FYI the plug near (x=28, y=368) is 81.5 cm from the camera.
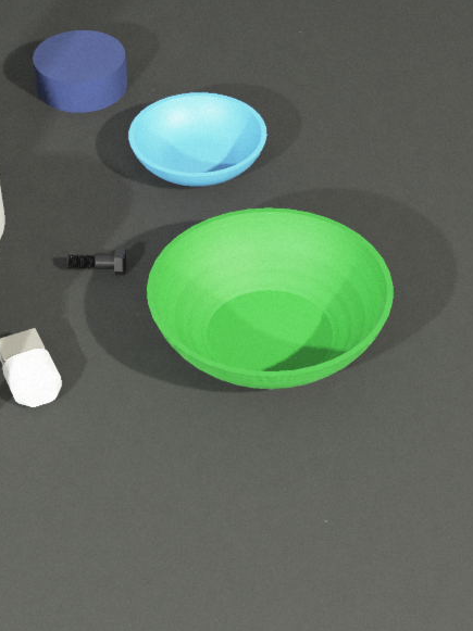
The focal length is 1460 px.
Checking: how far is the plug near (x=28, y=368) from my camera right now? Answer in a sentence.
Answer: The camera sees the plug near (x=28, y=368) at a depth of 81.5 cm.
